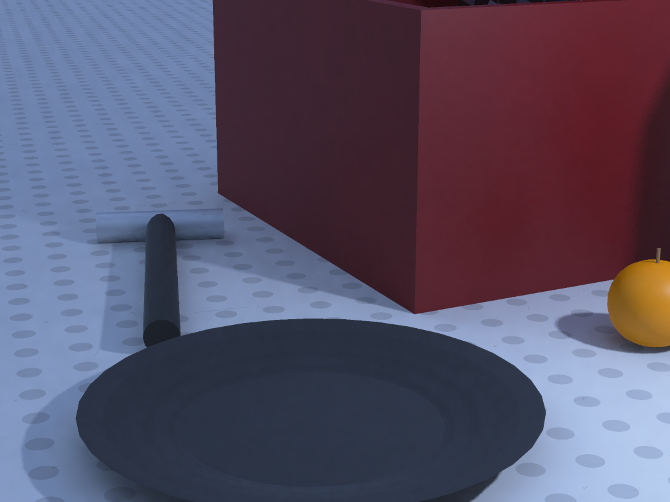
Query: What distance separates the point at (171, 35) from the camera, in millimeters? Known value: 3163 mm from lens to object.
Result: 3163
